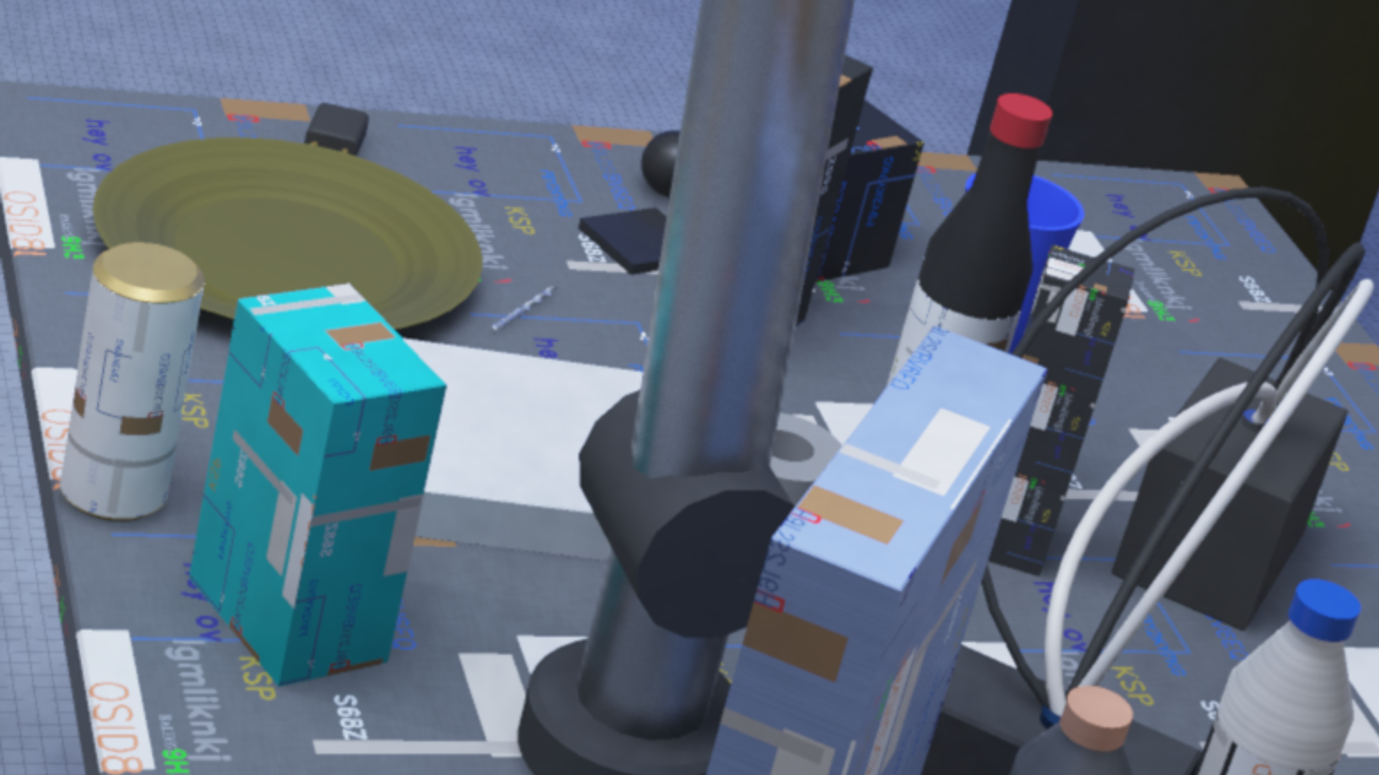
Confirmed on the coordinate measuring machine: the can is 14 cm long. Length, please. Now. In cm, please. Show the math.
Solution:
Real size = 14.0 cm (from the question)
So the length is 14.0 cm.
